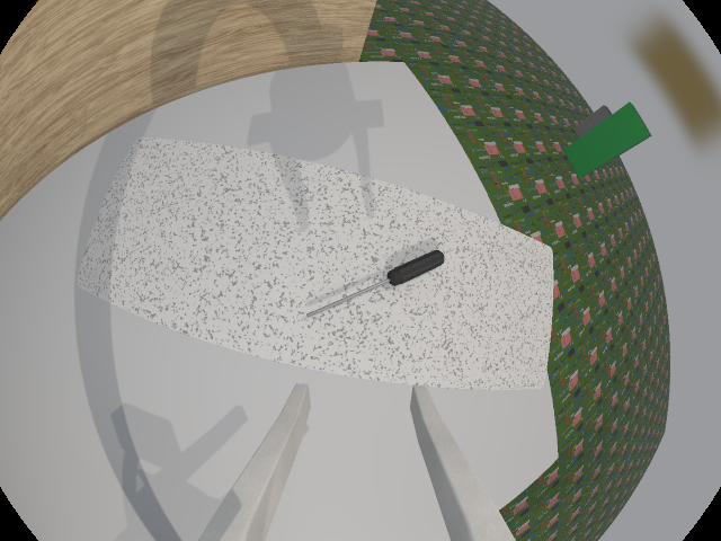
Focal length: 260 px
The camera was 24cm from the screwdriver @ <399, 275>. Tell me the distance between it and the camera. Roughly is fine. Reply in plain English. The depth is 24cm.
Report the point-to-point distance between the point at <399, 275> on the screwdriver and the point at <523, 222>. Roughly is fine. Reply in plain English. 144cm
